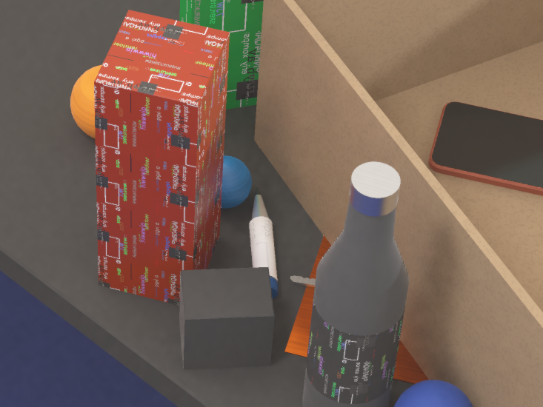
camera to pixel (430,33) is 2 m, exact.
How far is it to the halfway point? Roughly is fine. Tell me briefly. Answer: Going by the figure you gave, it's 1 m.
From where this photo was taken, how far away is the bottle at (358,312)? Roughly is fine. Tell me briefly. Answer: The camera sees the bottle at (358,312) at a depth of 1.6 m.
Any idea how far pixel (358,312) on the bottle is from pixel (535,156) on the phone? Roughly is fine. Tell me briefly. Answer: The distance from pixel (358,312) on the bottle to pixel (535,156) on the phone is 0.4 m.
